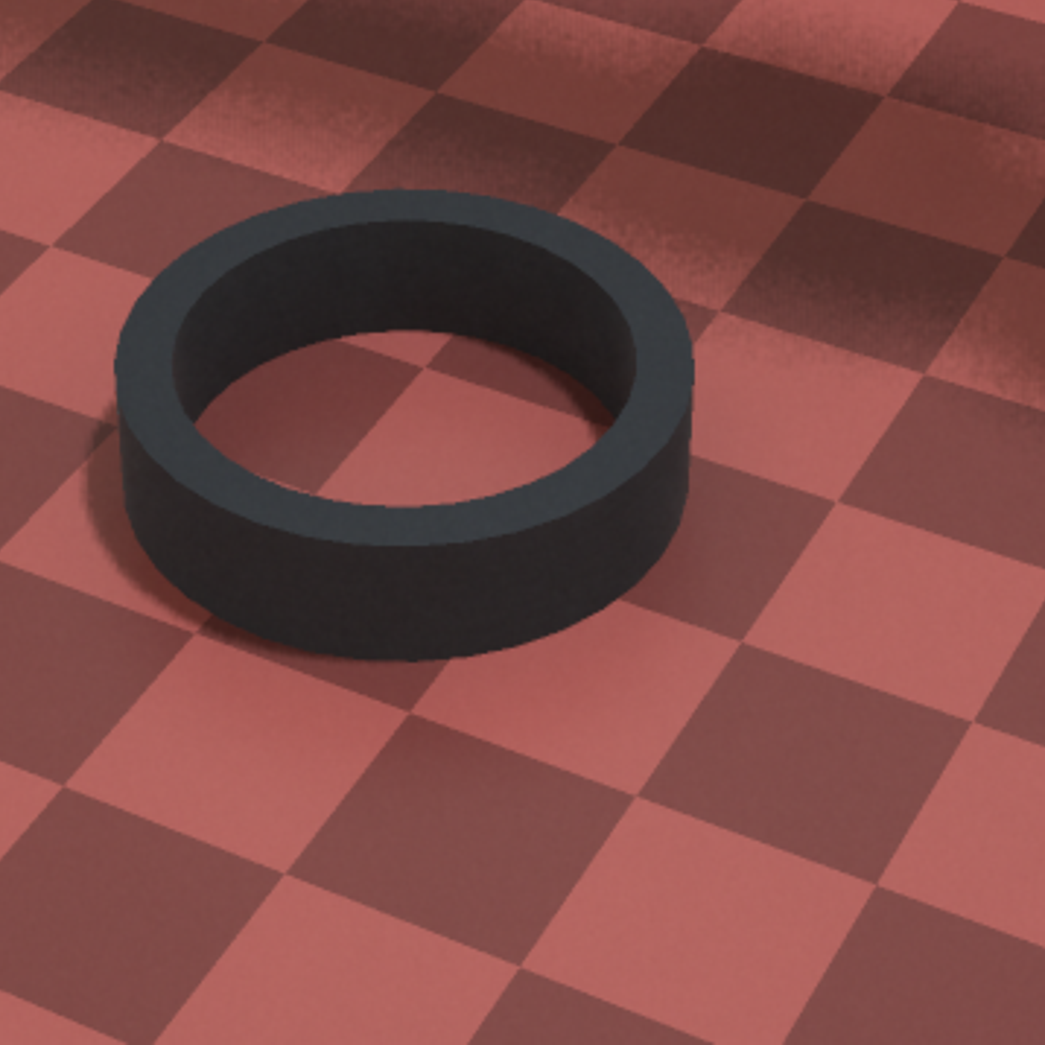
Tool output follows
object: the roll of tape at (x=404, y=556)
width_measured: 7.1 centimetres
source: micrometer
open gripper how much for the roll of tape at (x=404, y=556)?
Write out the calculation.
Physical size ~ 7.1 cm (your figure)
Answer: 7.1 cm
